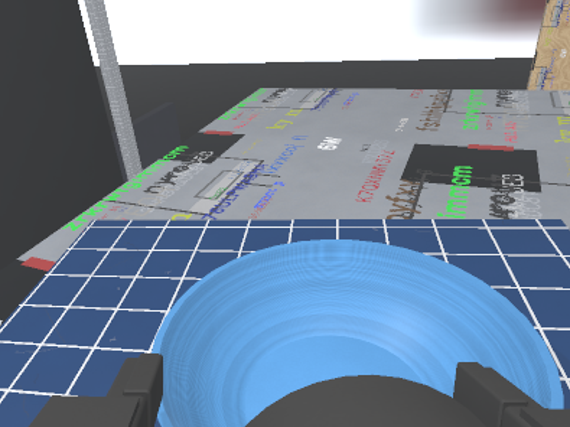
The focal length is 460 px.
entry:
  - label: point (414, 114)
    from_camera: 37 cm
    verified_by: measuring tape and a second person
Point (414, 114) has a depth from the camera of 37 cm.
